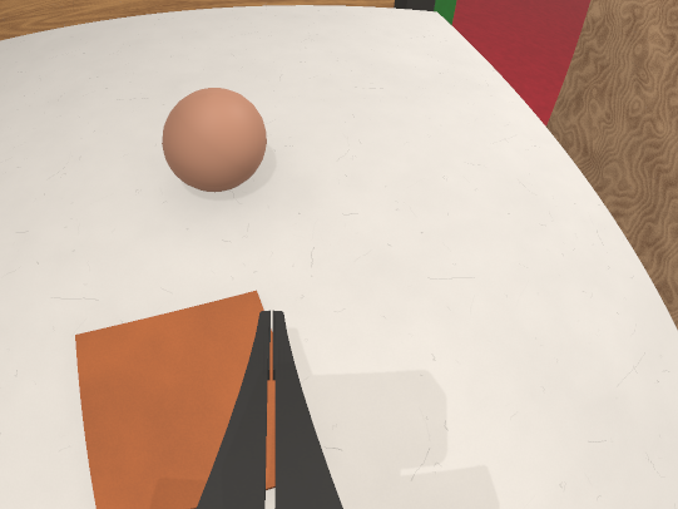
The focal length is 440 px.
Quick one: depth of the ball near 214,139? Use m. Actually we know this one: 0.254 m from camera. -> Seen from the camera, the ball near 214,139 lies at a depth of 0.254 m.
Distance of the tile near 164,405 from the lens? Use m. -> The range from the camera to the tile near 164,405 is 0.199 m.
